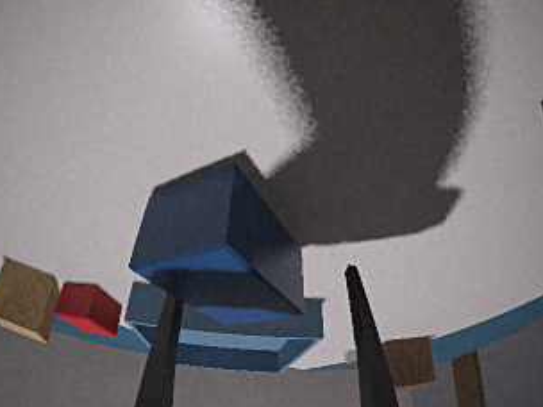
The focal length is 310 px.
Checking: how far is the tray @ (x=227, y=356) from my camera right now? Depth: 28.4 cm.
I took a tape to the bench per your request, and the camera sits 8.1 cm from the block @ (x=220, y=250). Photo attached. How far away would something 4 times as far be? Going by the figure you gave, it's 32.4 cm.
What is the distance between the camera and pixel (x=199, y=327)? 16.7 cm from the camera.
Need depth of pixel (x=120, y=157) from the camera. 9.9 cm.
